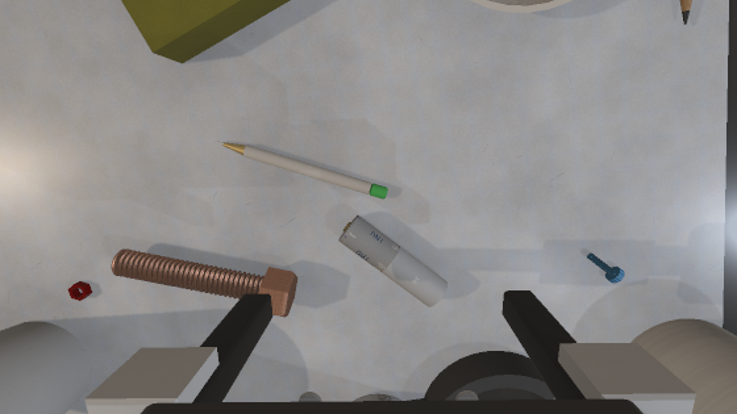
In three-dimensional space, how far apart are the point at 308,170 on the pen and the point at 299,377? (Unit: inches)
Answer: 5.3 in
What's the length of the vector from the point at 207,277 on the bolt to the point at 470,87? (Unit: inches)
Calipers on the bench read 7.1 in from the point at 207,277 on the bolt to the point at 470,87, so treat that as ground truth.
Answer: 7.1 in
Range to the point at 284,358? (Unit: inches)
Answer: 9.3 in
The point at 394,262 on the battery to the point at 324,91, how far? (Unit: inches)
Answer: 4 in
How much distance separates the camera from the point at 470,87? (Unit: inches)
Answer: 7.9 in
